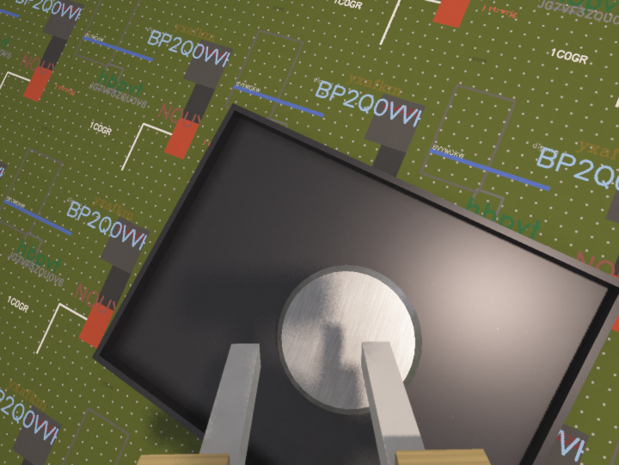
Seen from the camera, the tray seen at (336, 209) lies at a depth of 28 centimetres.
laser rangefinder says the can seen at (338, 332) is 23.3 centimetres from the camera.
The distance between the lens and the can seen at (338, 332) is 23.3 centimetres.
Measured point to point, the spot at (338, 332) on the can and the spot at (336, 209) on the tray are 8.8 centimetres apart.
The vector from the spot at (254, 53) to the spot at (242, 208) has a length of 12.6 centimetres.
